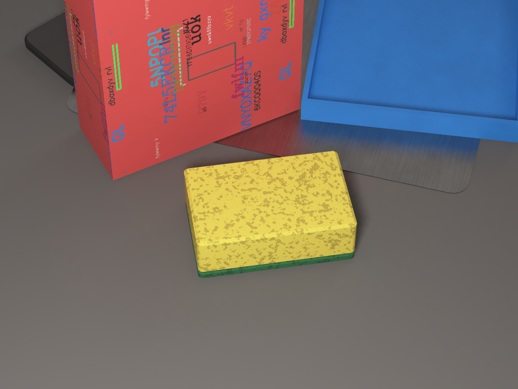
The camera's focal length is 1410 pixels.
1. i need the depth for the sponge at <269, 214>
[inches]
38 inches
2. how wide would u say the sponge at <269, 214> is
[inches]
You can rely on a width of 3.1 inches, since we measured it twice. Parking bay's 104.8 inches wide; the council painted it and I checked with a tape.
3.1 inches
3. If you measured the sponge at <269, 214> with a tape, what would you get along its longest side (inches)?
4.4 inches
